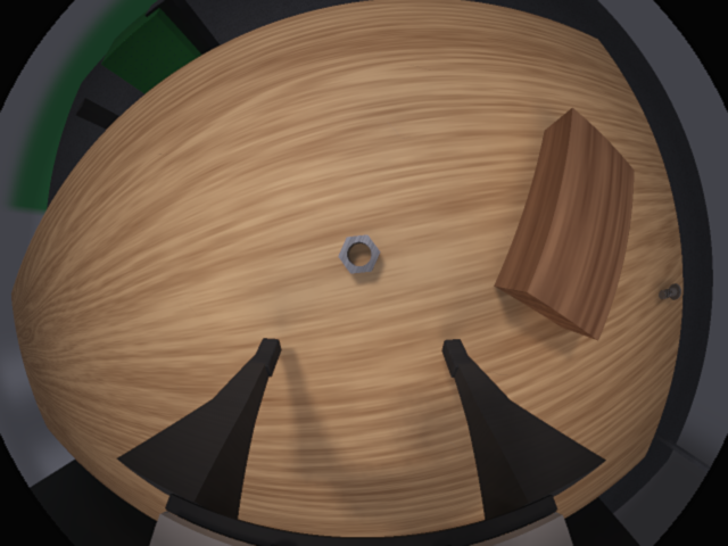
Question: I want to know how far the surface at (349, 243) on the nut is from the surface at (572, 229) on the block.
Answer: 10 cm

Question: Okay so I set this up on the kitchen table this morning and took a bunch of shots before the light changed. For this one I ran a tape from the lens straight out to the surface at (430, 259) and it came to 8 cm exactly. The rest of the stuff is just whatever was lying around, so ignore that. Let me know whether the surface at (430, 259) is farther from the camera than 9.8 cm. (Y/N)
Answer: N

